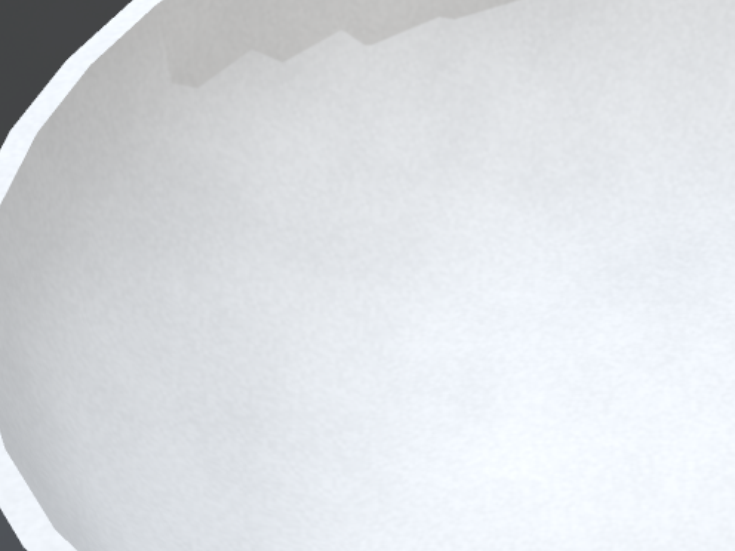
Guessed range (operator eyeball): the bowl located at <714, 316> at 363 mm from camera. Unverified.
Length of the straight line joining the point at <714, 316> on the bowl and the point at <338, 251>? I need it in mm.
42 mm
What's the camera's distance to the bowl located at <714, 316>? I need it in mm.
264 mm
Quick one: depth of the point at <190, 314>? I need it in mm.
260 mm
